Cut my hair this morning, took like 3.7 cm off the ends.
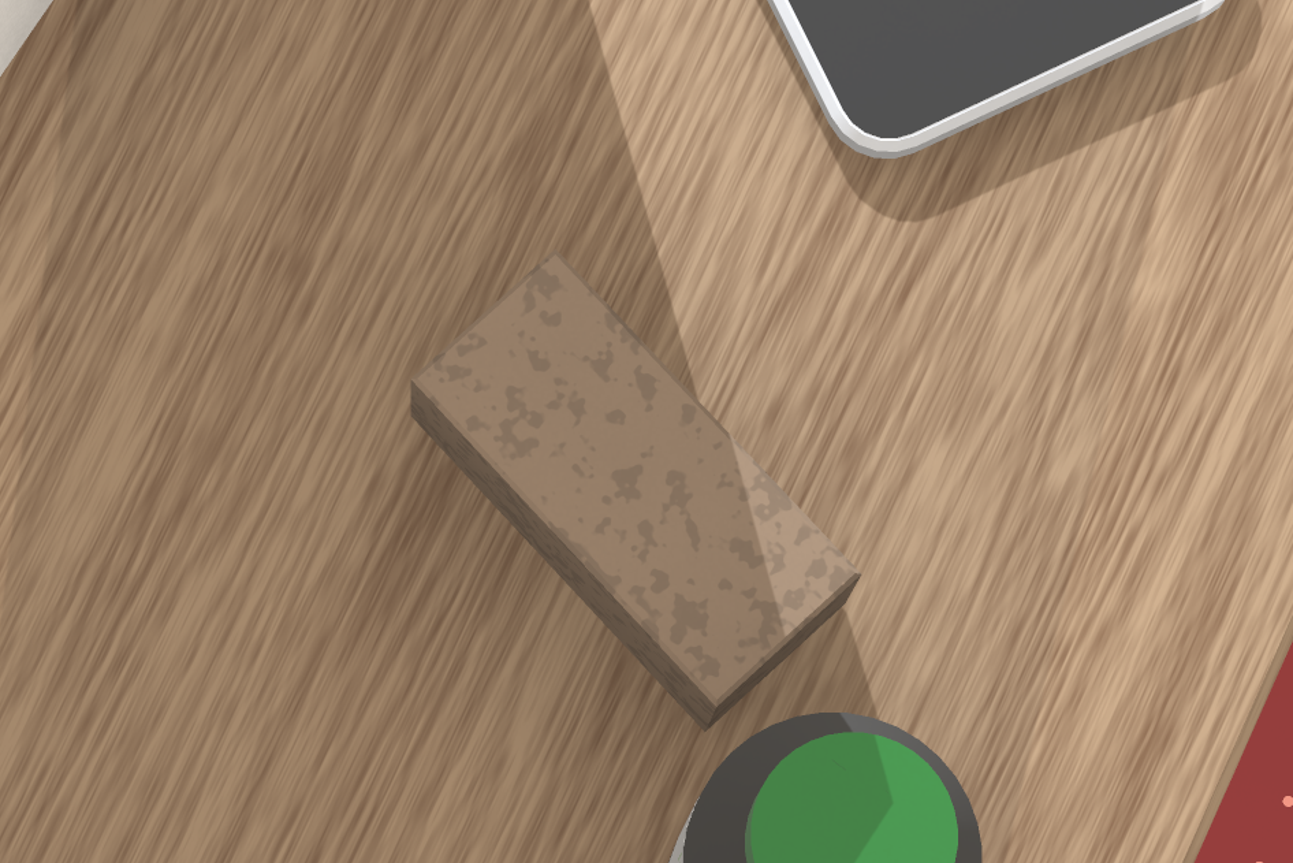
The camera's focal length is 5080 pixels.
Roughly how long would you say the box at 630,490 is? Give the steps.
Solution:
Distance ≈ 82.6 cm
Endpoints: (474, 321), (786, 656)
Apparent span = √((786 − 474)² + (656 − 321)²) = 458 px
True span = distance × apparent span / focal length = 82.6 × 458 / 5080 = 7.4 cm
